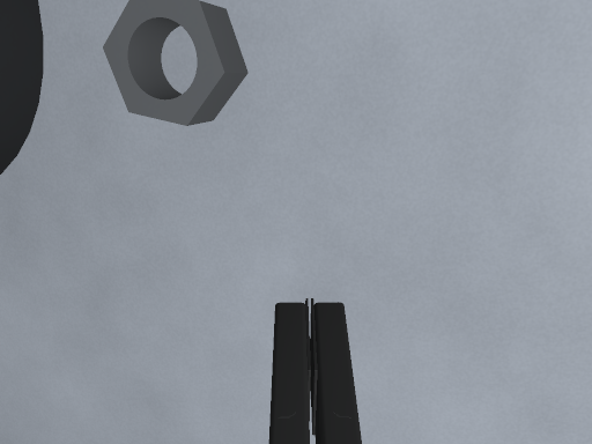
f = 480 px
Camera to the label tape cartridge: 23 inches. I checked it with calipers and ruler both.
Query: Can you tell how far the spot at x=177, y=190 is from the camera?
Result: 5 inches.
